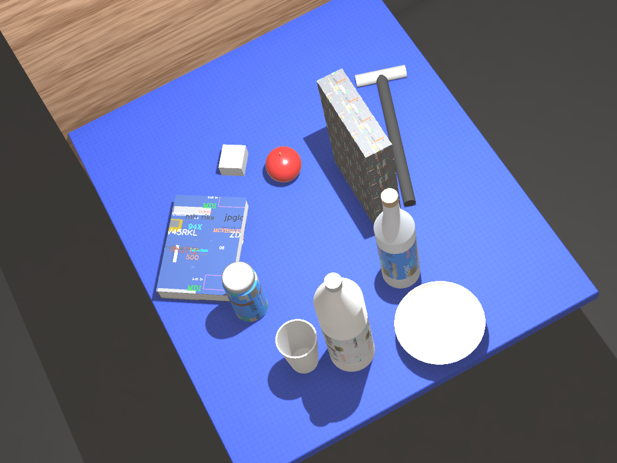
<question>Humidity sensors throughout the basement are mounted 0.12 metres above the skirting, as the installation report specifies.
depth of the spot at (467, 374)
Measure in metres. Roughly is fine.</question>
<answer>2.8 metres</answer>
